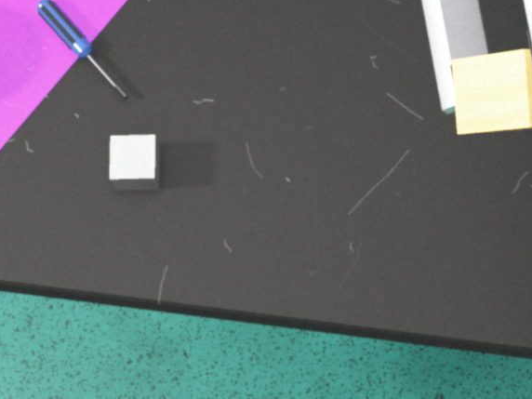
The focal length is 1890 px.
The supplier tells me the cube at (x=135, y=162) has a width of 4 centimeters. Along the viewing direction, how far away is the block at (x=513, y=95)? Around 105 centimeters
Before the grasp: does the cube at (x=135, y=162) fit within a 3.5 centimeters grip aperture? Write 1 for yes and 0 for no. 0
